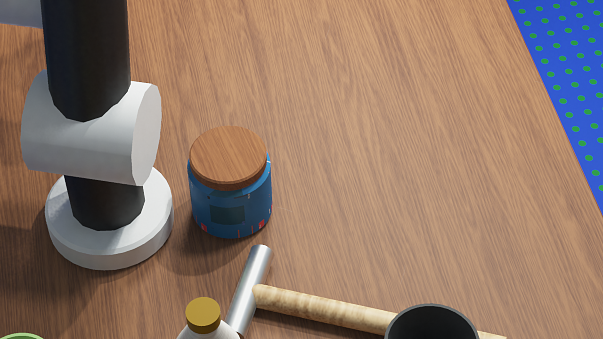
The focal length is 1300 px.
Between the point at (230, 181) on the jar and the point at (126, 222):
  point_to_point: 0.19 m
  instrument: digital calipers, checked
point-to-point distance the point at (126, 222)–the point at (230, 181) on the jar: 0.19 m
